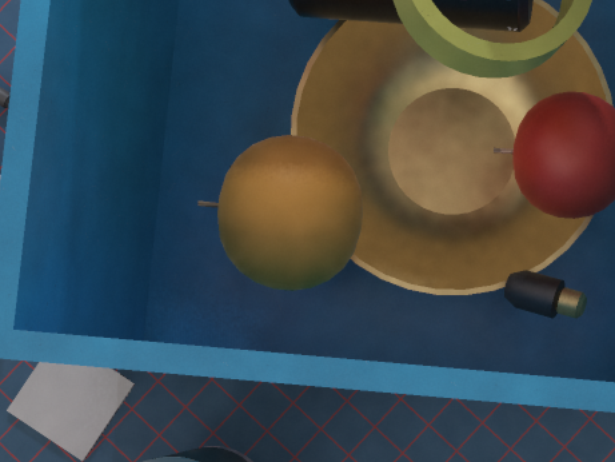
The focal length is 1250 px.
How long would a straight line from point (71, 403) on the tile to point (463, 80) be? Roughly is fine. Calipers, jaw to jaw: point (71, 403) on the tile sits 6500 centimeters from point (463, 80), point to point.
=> That 6500 centimeters doesn't fit this picture. I'd estimate 29 centimeters.
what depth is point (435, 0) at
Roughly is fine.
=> I'd estimate 62 centimeters.
